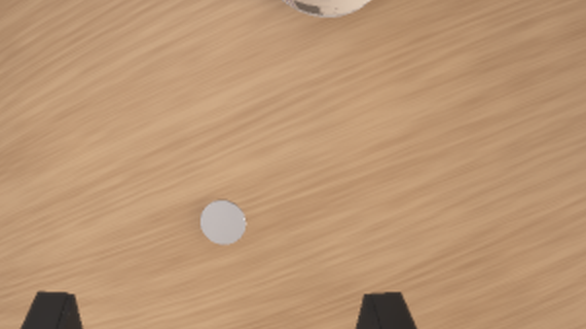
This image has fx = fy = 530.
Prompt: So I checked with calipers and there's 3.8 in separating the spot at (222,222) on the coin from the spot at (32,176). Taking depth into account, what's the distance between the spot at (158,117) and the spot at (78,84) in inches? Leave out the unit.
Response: 1.6

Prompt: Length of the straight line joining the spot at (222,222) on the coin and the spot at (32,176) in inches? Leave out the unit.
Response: 3.8

